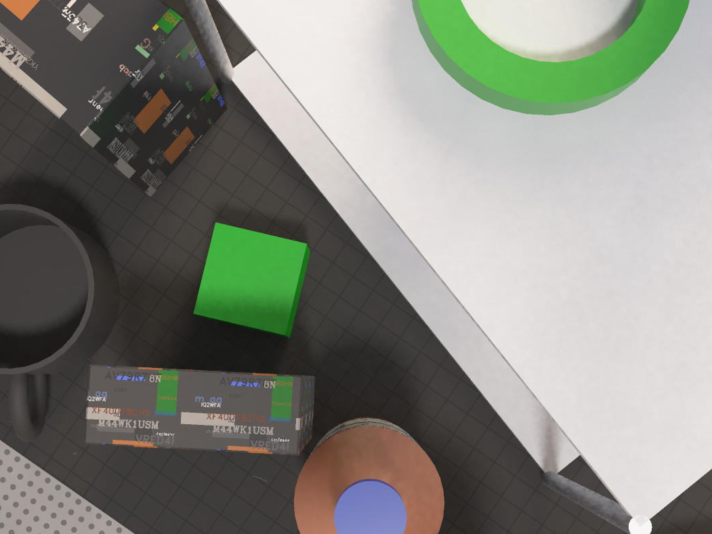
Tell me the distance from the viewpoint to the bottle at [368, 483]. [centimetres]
roughly 56.4 cm
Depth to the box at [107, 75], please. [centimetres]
roughly 60 cm
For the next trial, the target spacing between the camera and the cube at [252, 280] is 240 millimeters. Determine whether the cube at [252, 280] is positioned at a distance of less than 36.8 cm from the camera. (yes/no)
no
